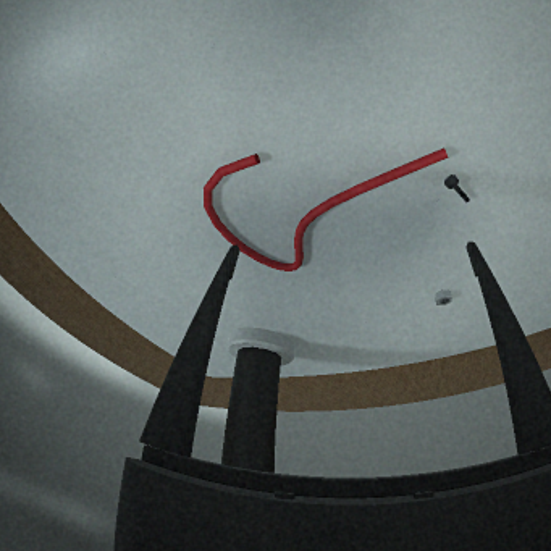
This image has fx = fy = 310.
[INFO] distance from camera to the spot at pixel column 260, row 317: 0.36 m.
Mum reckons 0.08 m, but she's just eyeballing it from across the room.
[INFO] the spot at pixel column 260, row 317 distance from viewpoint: 0.36 m.
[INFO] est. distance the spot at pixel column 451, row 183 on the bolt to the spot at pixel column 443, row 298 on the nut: 0.14 m.
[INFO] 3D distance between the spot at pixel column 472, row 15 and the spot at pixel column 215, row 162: 0.18 m.
